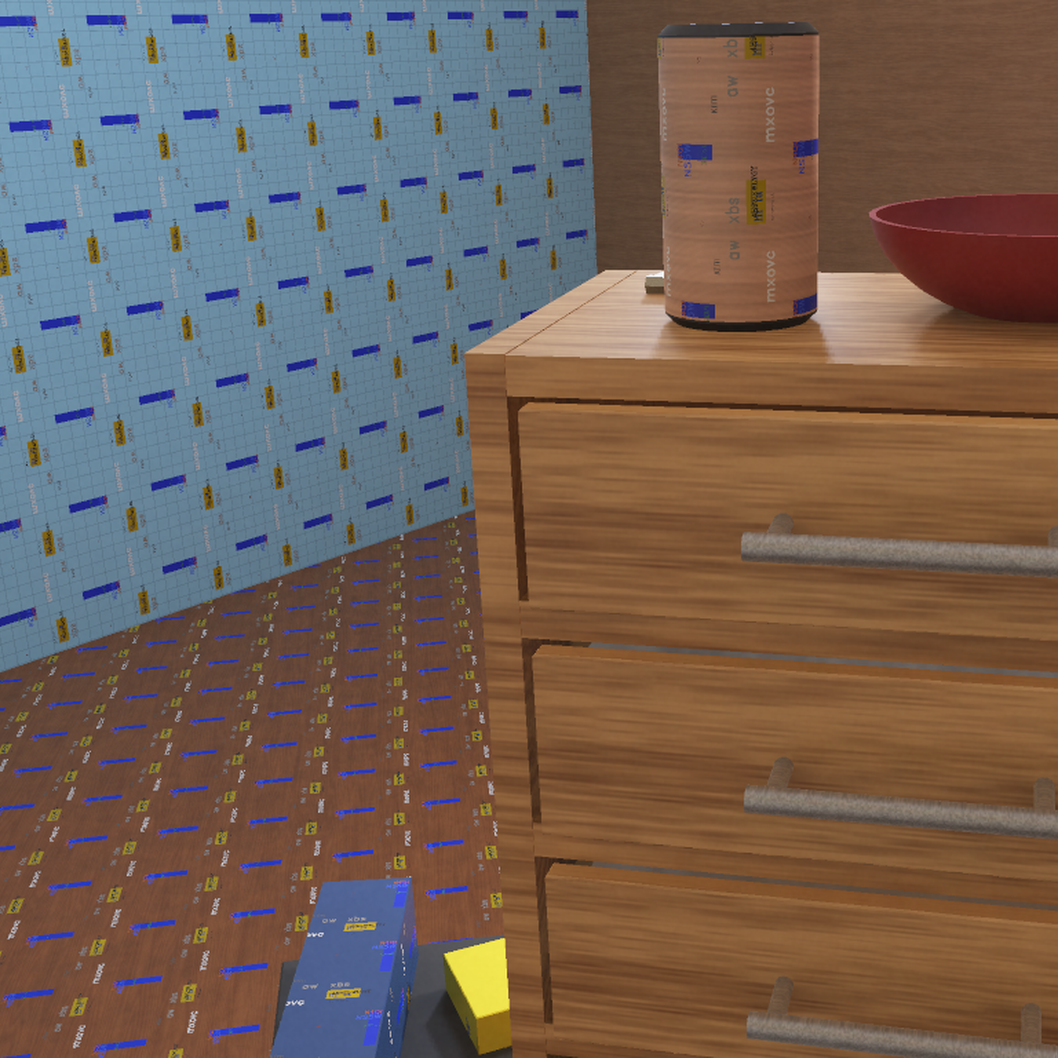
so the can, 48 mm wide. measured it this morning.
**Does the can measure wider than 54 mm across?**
no

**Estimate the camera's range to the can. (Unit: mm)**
459 mm

